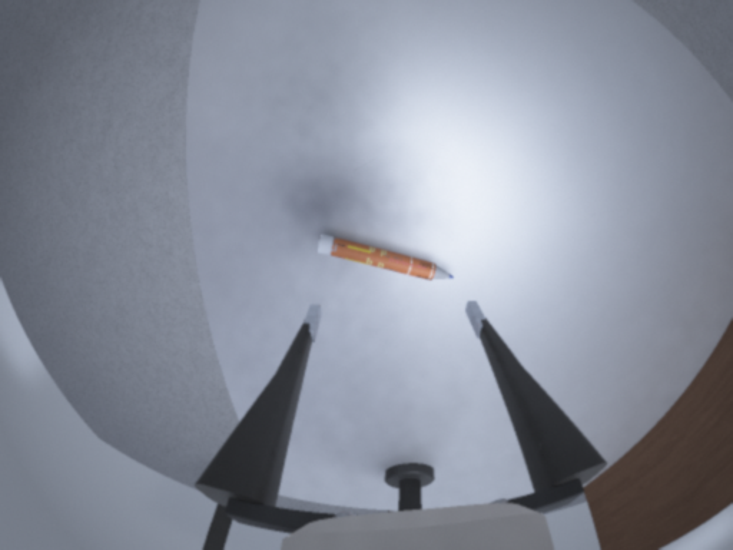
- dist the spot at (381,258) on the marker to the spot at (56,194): 2.024 meters
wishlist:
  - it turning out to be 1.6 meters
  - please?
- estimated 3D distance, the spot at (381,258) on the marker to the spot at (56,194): 2.024 meters
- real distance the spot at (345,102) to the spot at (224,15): 0.137 meters
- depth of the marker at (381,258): 0.224 meters
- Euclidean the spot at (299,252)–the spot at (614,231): 0.305 meters
